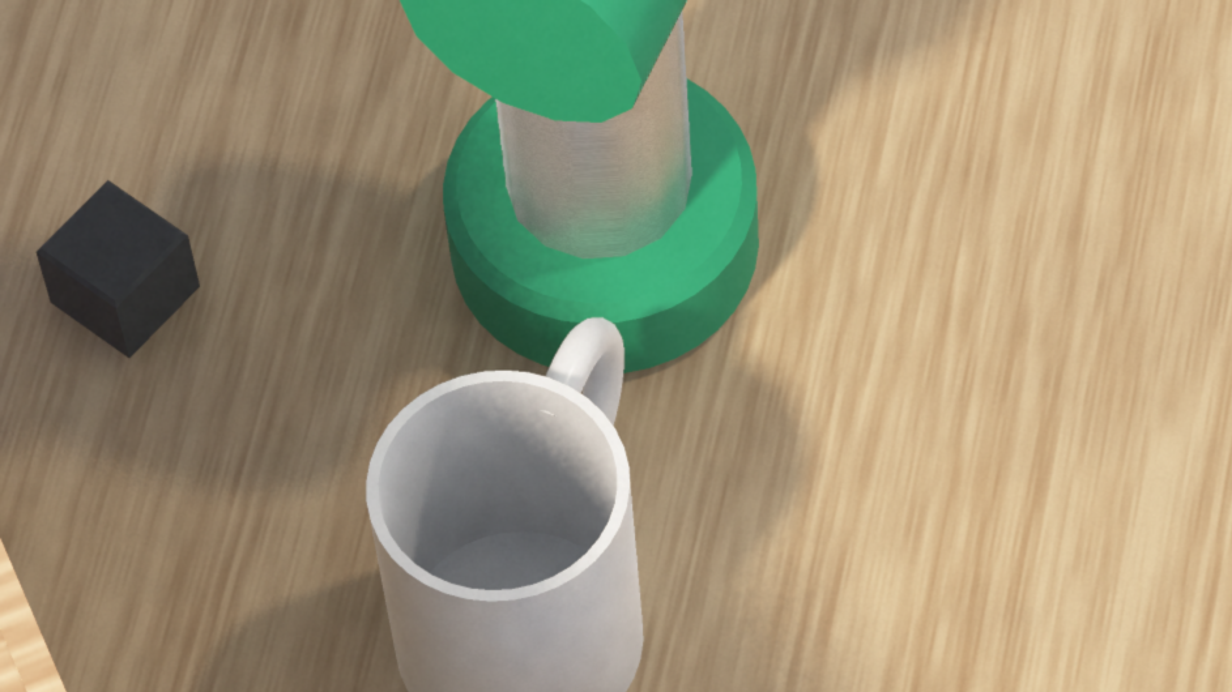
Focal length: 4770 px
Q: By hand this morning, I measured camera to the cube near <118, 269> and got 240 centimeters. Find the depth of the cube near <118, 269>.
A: Based on your figure, 240 centimeters.
